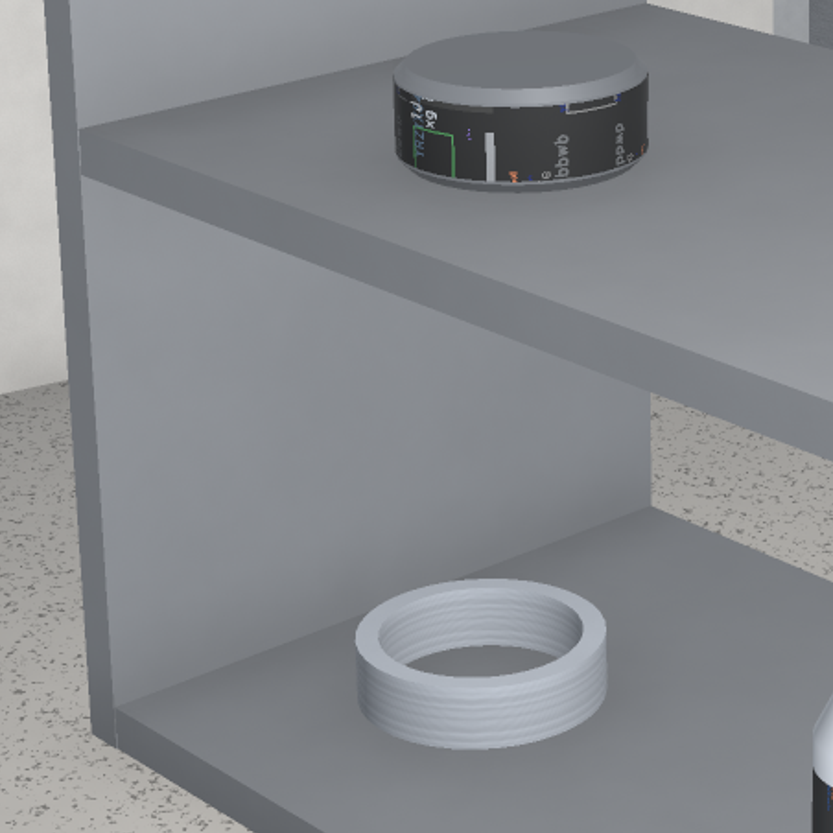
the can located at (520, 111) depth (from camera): 95.8 centimetres
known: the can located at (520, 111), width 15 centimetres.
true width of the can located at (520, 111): 15 centimetres
